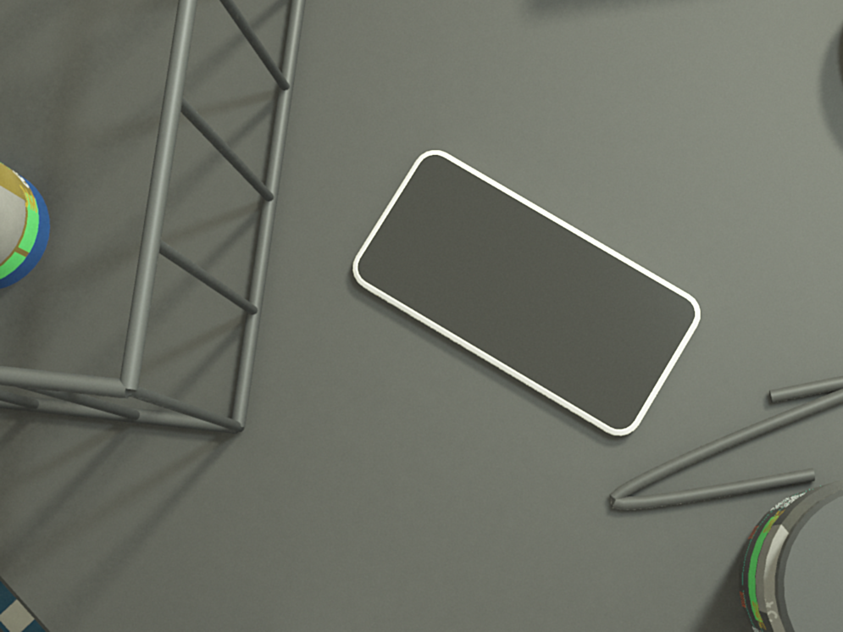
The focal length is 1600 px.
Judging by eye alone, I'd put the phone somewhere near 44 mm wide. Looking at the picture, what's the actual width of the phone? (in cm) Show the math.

Depth ≈ 71.3 cm
Endpoints: (486, 359), (566, 224)
Span in the image = √((566 - 486)² + (359 - 224)²) = 157 px
True span = depth × span in the image / focal length = 71.3 × 157 / 1600 = 7.0 cm
